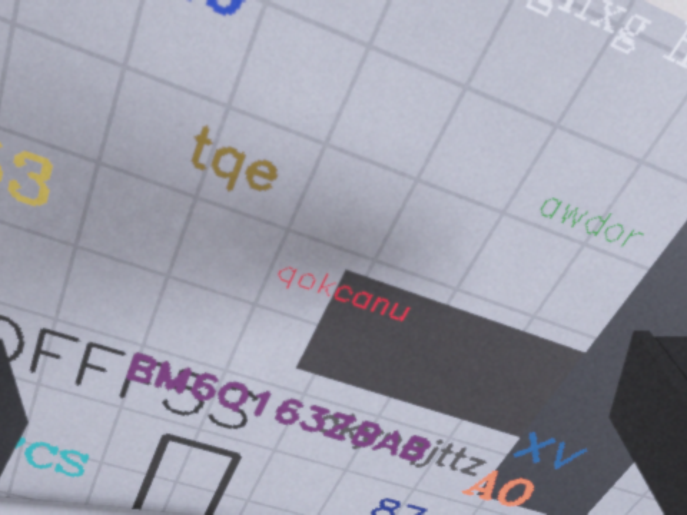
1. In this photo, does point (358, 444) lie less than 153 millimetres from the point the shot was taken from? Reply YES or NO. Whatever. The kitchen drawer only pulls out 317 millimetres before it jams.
YES
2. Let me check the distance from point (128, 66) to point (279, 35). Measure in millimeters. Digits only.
23
